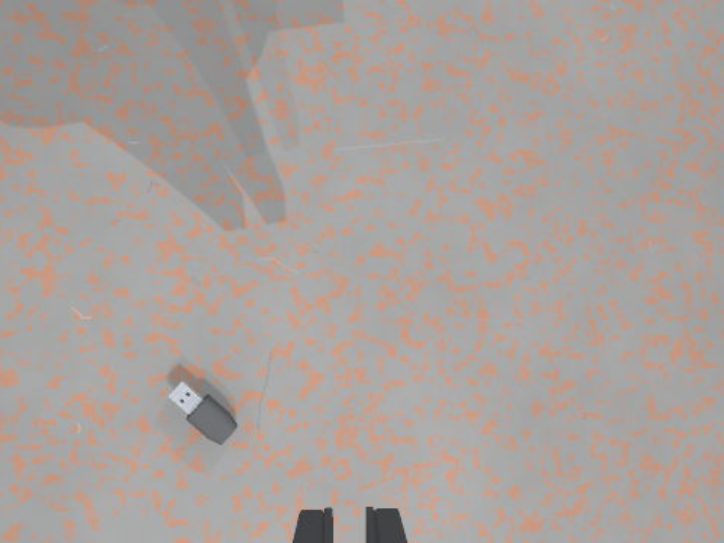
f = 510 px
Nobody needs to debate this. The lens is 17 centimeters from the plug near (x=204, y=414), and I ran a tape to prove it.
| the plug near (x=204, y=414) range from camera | 17 centimeters |
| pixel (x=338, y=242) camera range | 20 centimeters |
